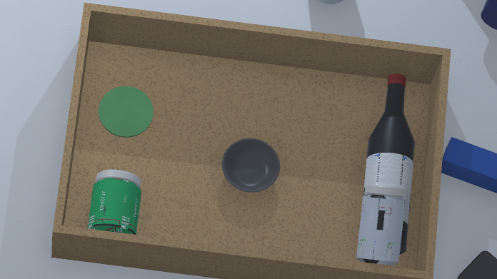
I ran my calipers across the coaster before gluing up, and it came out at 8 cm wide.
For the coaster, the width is 8 cm.
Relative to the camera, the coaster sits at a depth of 337 cm.
